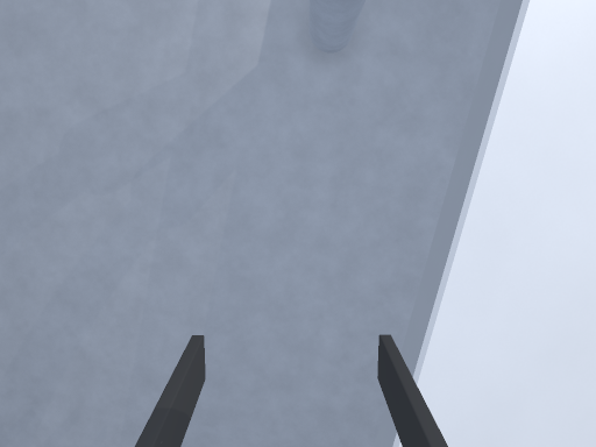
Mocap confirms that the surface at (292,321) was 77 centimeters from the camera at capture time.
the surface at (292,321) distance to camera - 77 centimeters
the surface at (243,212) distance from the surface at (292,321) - 21 centimeters
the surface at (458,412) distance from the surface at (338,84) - 62 centimeters
